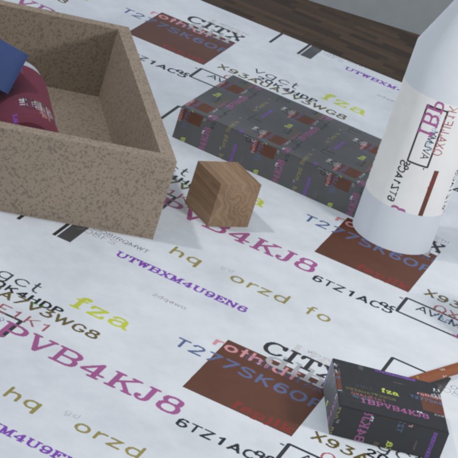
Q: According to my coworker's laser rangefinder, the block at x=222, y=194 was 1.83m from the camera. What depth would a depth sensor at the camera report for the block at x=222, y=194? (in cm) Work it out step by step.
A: Distance ≈ 183.0 cm (as stated)
There's nothing to calculate: the depth is 183.0 cm.
